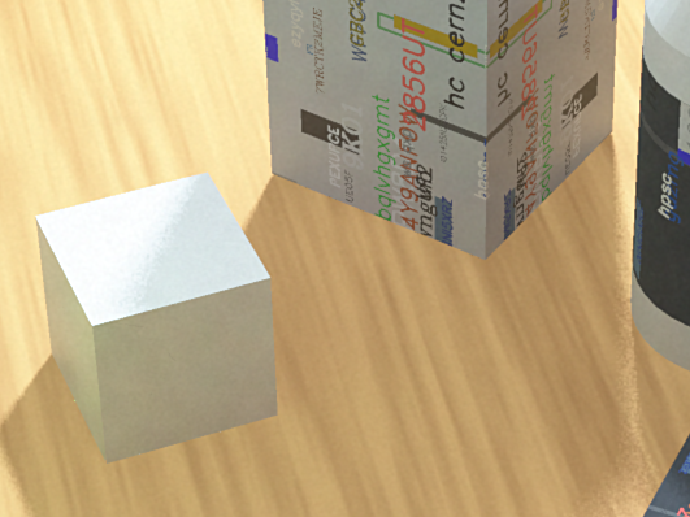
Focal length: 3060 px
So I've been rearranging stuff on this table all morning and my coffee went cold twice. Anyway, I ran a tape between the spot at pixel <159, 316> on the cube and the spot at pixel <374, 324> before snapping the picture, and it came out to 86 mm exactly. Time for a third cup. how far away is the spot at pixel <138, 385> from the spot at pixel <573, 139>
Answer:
168 mm
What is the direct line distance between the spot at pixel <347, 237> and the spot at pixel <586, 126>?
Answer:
79 mm
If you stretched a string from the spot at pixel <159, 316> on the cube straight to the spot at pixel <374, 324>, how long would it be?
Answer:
86 mm
